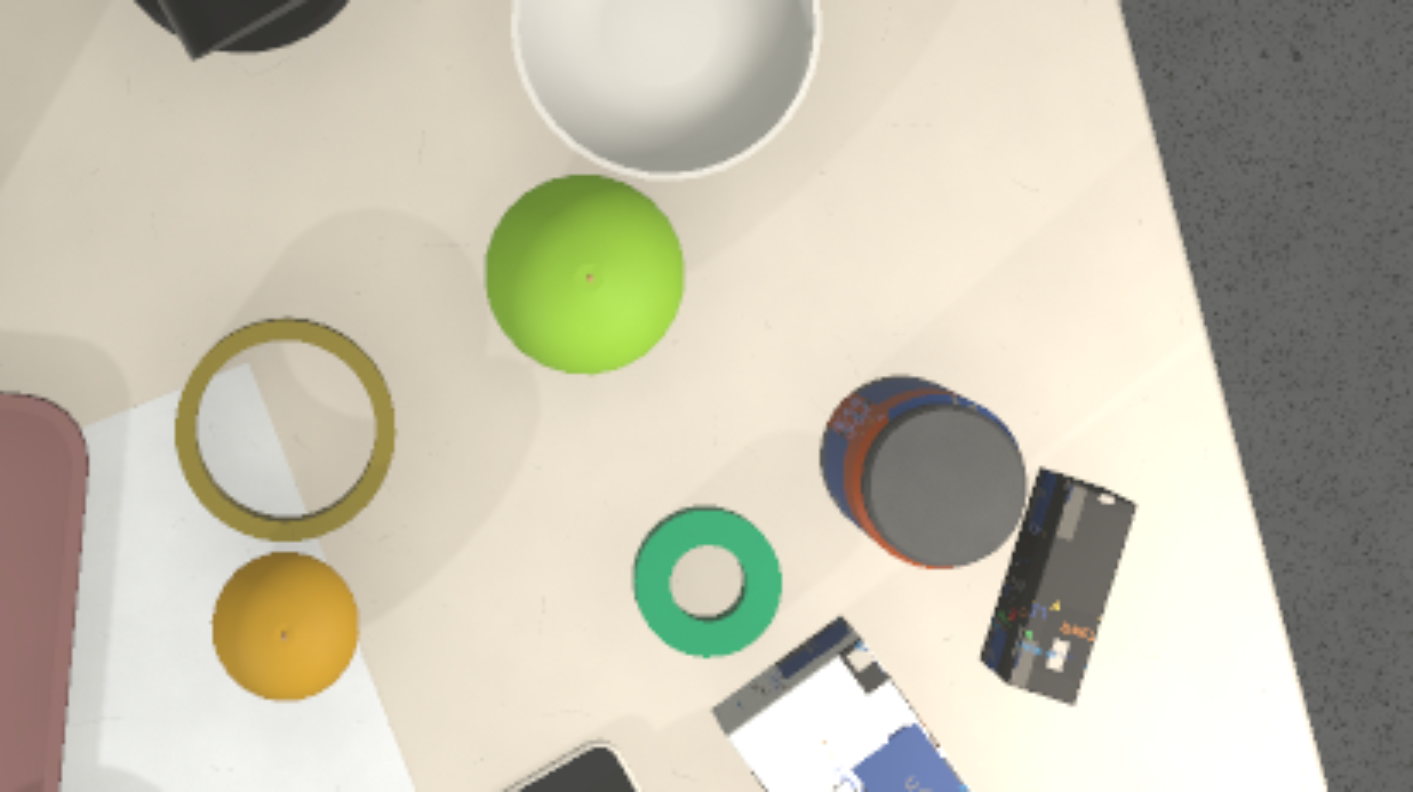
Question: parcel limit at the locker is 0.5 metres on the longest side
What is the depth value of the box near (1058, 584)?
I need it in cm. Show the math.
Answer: Real span ≈ 8.6 cm
Endpoints: (1025, 686), (1089, 483)
Span in the image = √((1089 − 1025)² + (686 − 483)²) = 213 px
Focal length ≈ 3890 px
Distance = focal length × real span ÷ span in the image = 3890 × 8.6 ÷ 213 = 157.1 cm
